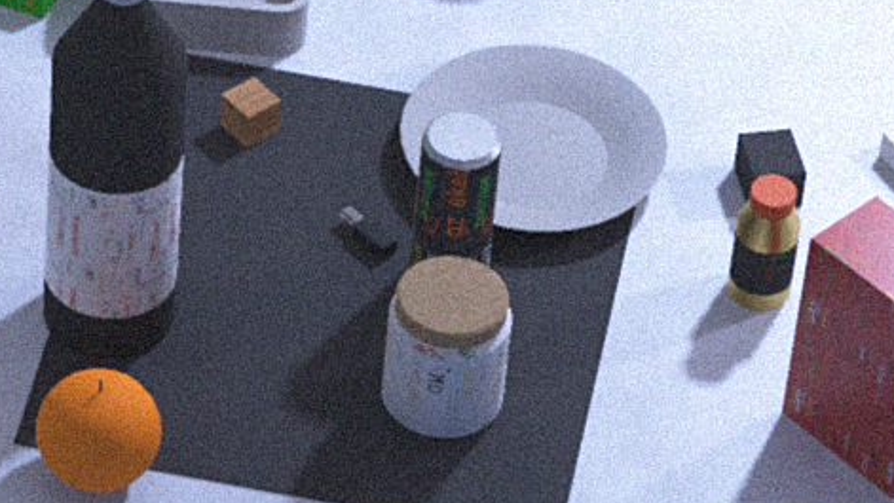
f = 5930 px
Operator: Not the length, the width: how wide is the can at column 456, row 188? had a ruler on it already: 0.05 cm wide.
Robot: About 0.05 m, going by the photo. Is 0.05 cm a typo?
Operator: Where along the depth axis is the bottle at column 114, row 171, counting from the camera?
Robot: 3.82 m.
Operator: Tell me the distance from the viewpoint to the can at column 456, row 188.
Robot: 3.91 m.
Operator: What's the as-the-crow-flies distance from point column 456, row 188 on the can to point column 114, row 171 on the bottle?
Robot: 0.24 m.
